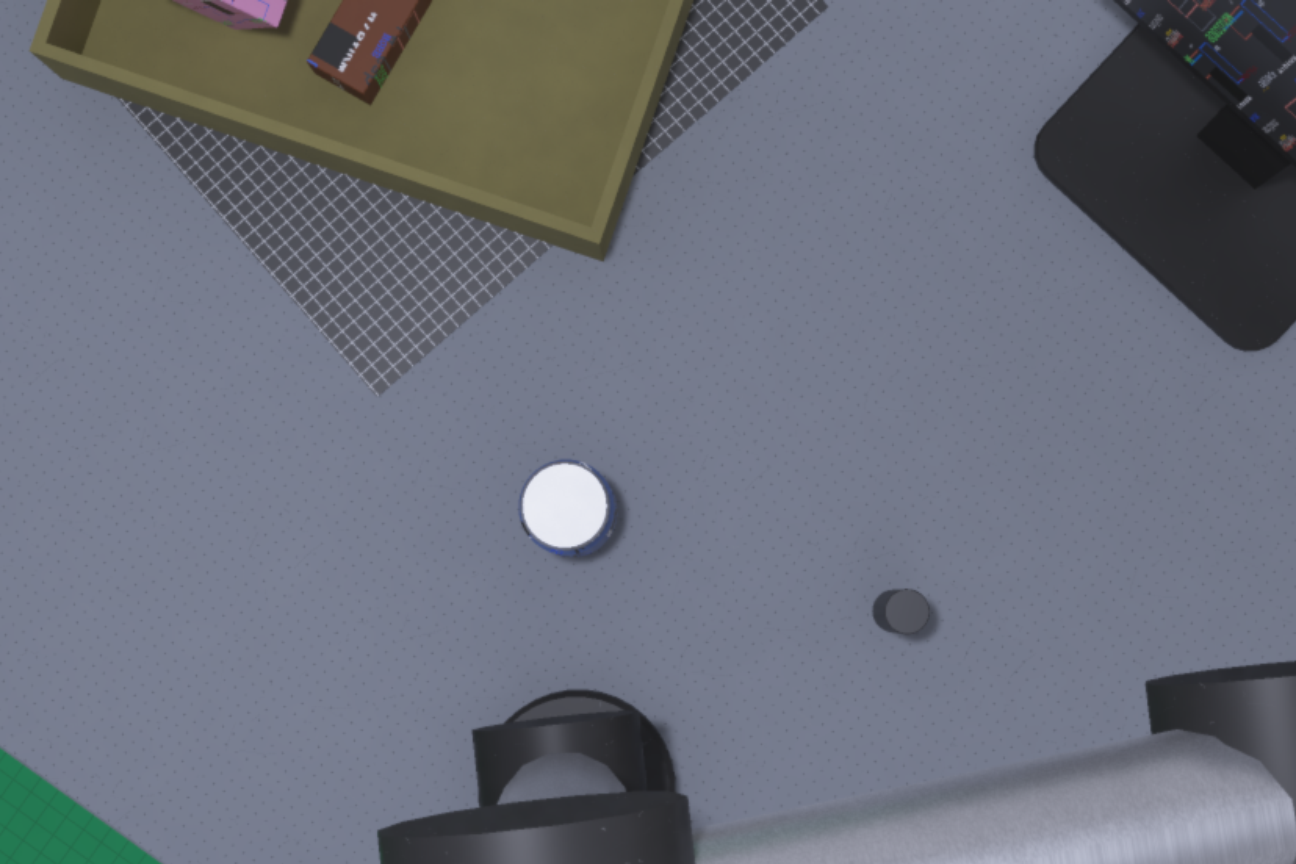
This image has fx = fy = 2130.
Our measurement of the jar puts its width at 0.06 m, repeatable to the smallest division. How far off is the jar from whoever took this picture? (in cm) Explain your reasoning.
True size ≈ 6.0 cm (as stated)
Endpoints: (524, 486), (612, 530)
Apparent size = sqrt((612 - 524)^2 + (530 - 486)^2) = 98 px
Depth = focal length * true size / apparent size = 2130 * 6.0 / 98 = 130.4 cm
